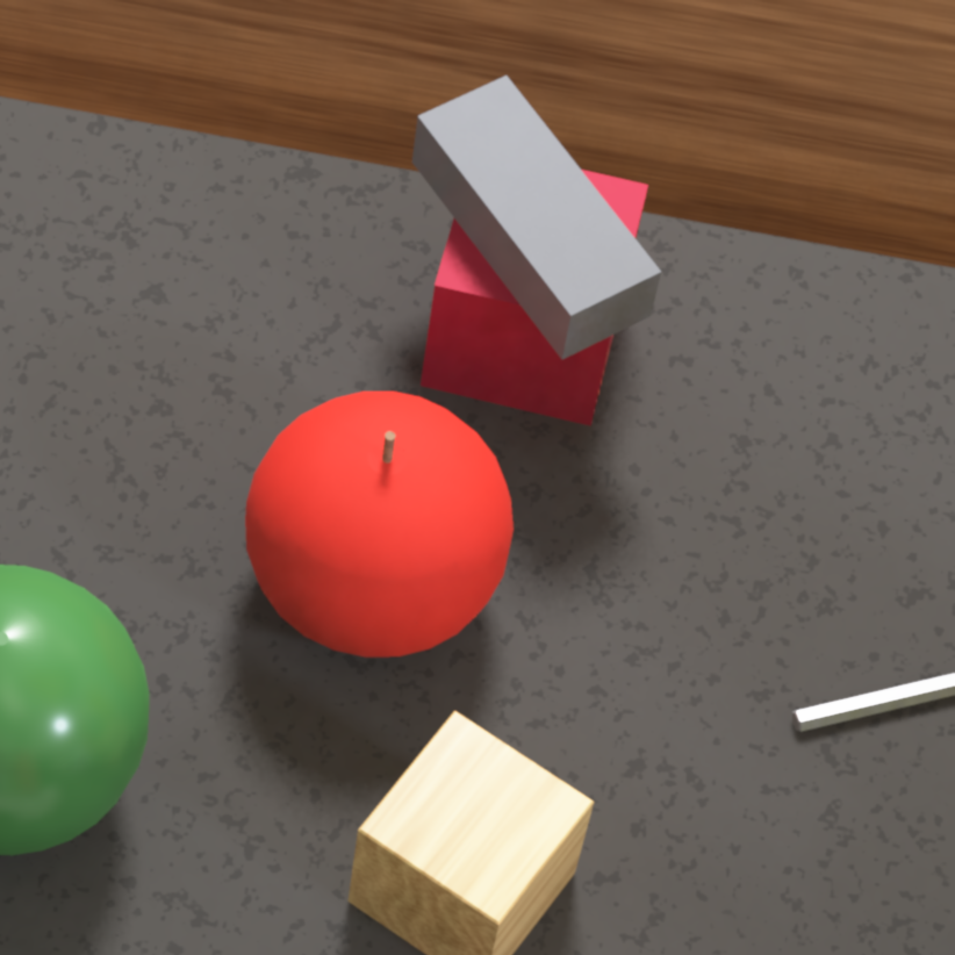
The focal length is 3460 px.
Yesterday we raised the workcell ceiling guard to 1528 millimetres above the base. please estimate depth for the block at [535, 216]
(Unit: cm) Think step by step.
True span ≈ 3.2 cm
Opposite edges: (482, 255), (586, 176)
Apparent span = √((586 - 482)² + (255 - 176)²) = 131 px
Distance = focal length × true span / apparent span = 3460 × 3.2 / 131 = 84.5 cm
